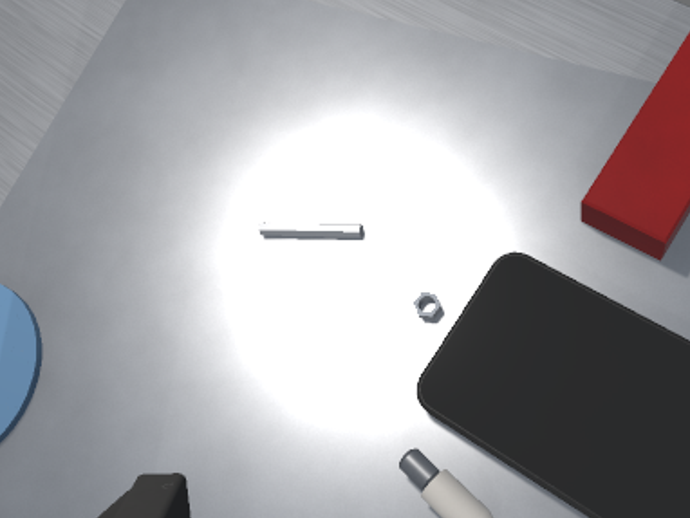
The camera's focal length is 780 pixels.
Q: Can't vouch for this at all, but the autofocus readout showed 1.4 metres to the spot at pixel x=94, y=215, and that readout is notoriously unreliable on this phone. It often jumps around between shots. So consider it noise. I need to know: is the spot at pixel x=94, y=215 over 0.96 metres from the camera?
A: no
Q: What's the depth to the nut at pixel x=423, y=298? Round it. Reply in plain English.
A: Around 0.31 metres.
